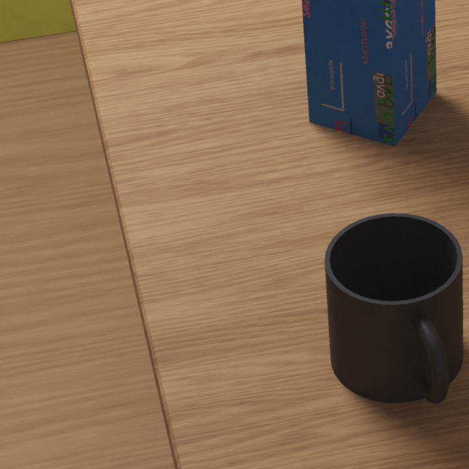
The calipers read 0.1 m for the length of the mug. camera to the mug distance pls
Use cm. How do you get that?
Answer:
Physical size = 10.0 cm (given)
Edge pixels: (393, 213), (393, 402)
Size in pixels = 402 − 213 = 189 px
Focal length ≈ 2300 px
Distance = focal length × physical size / size in pixels = 2300 × 10.0 / 189 = 121.7 cm
